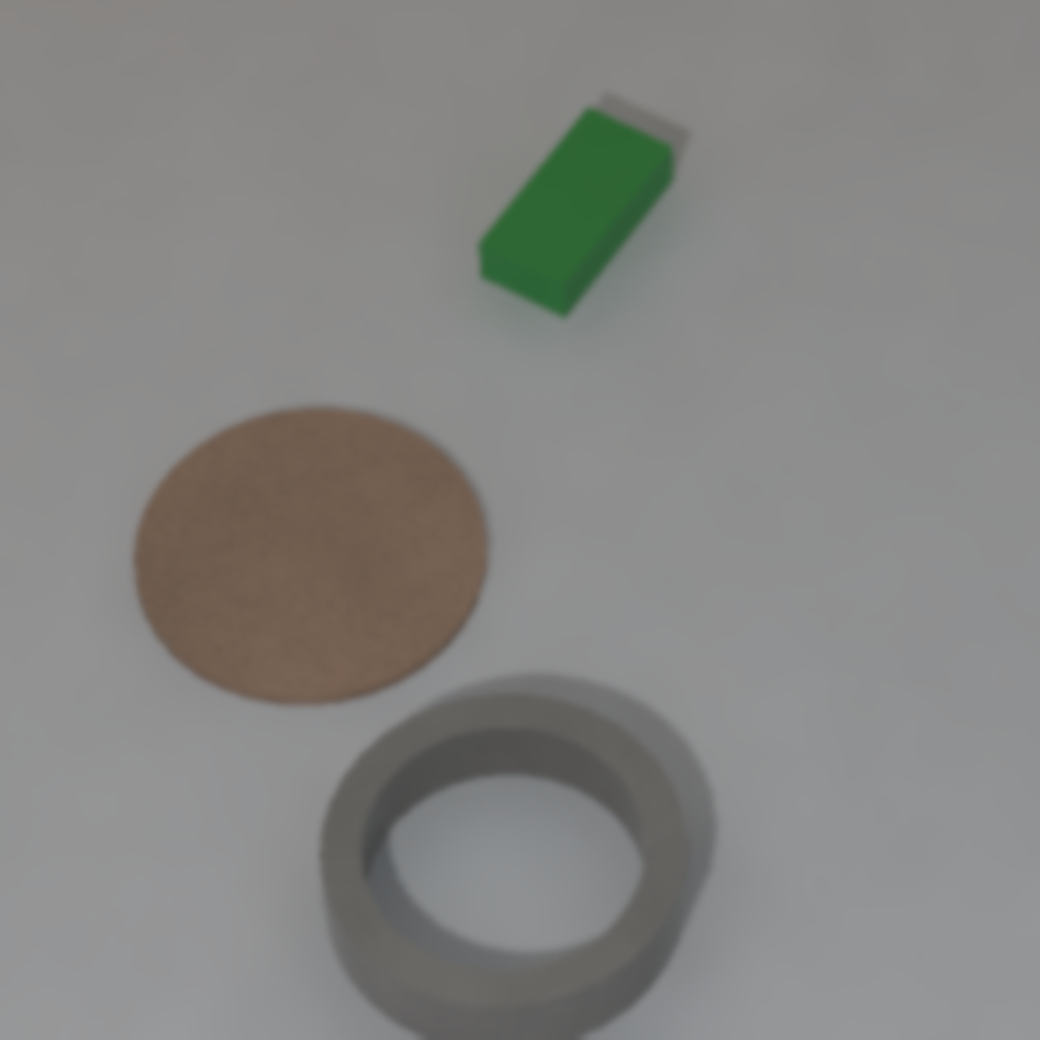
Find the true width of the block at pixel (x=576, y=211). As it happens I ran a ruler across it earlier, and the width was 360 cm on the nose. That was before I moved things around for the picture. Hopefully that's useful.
About 3 cm, going by the photo. Is 360 cm a typo?

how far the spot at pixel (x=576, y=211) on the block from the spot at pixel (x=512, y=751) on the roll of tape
18 cm

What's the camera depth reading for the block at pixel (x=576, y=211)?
172 cm

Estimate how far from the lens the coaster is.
166 cm

